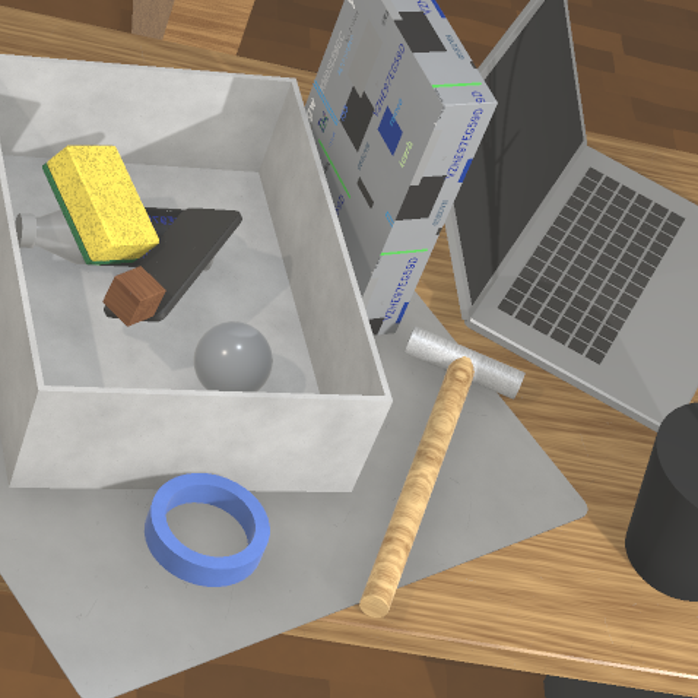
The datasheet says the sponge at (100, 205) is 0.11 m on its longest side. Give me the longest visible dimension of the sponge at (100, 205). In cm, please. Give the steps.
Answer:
Real span ≈ 11.0 cm (as stated)
There's nothing to calculate: the length is 11.0 cm.
